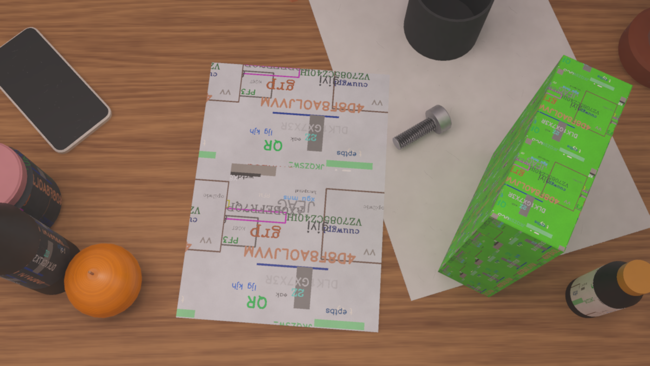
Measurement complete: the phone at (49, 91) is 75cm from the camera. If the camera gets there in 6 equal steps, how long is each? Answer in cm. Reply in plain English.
Going by the figure you gave, it's 12.5 cm.
